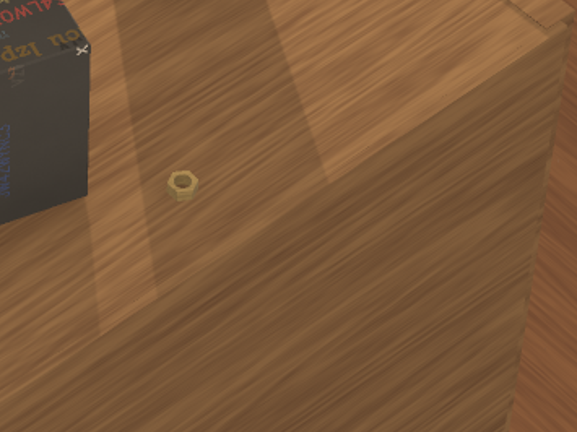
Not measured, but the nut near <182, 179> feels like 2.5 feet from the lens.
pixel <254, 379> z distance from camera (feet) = 4.5
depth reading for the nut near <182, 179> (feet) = 4.4
